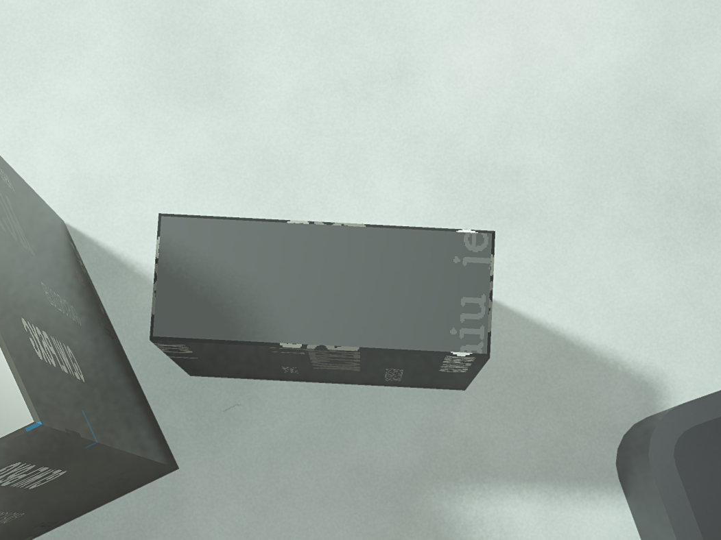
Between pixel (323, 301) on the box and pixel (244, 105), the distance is 12 cm.
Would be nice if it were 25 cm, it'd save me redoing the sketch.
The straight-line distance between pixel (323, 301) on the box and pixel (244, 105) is 12 cm.
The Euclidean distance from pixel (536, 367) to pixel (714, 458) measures 5 cm.
